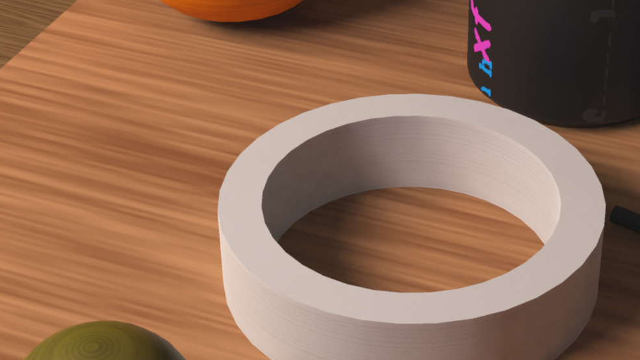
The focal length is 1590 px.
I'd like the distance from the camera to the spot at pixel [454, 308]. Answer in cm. 36.9
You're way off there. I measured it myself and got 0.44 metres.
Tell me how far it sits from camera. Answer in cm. 44
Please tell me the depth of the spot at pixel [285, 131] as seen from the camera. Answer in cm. 51.4
